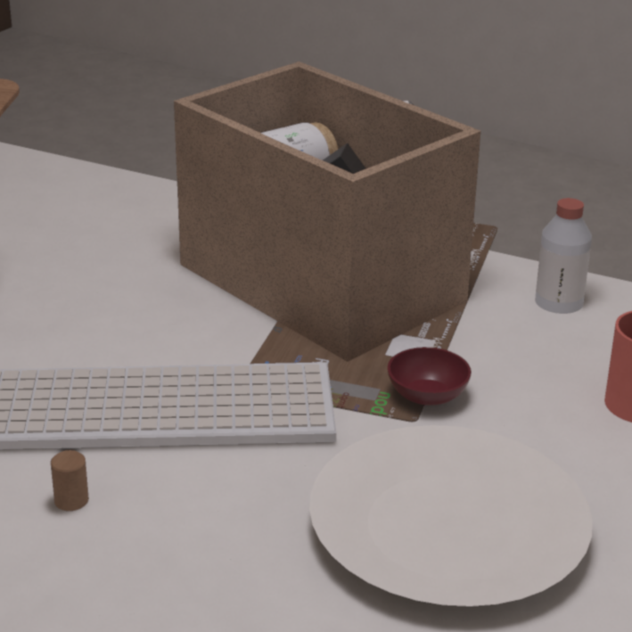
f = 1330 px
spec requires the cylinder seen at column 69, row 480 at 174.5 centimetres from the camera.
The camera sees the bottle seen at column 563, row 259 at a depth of 154.1 centimetres.
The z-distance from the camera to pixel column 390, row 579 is 115.6 centimetres.
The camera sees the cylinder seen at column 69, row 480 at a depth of 123.1 centimetres.
